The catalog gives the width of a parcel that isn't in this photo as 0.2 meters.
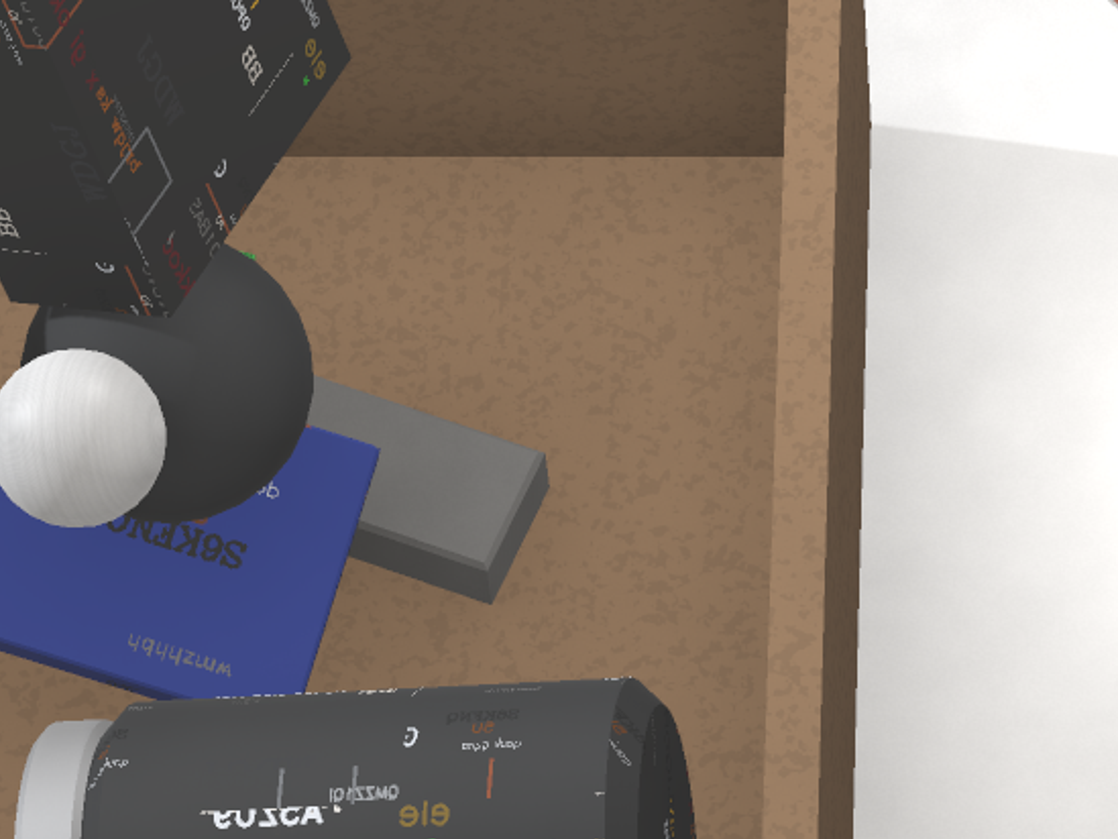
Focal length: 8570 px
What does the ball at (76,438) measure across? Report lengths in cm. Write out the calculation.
Distance from the camera ≈ 189.9 cm
Edge pixels: (2, 487), (149, 389)
Span in pixels = √((149 - 2)² + (487 - 389)²) = 177 px
Real span = distance from the camera · span in pixels / focal length = 189.9 · 177 / 8570 = 3.9 cm
